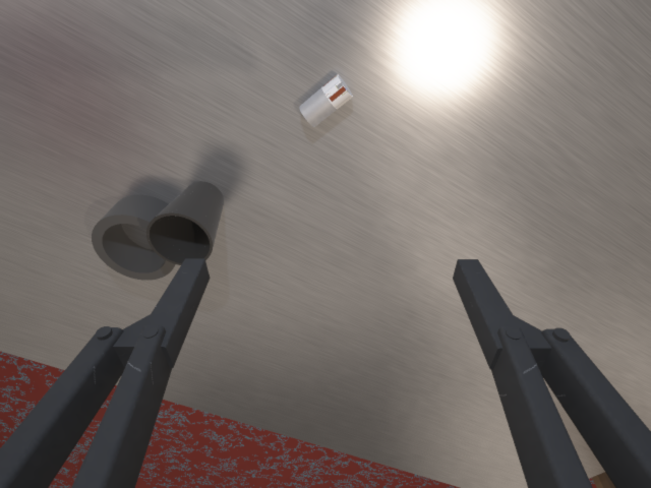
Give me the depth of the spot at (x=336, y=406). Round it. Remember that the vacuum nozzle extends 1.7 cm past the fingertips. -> 73 cm
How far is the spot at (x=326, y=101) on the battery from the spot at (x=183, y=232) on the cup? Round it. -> 22 cm
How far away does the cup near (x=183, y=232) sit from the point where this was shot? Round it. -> 43 cm
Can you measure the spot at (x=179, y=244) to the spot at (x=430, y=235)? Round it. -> 32 cm
